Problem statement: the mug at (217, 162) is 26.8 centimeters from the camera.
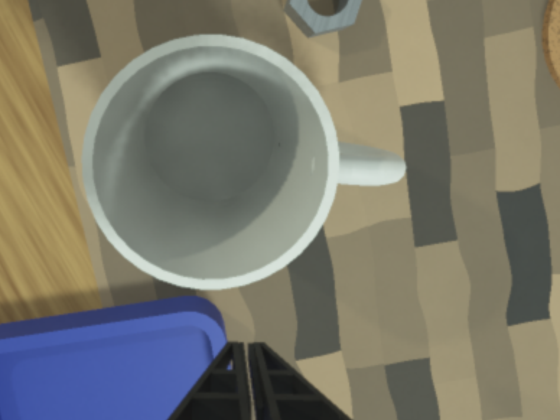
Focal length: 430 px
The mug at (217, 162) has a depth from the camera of 26.8 centimeters.
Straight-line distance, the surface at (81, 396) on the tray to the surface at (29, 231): 12.1 centimeters.
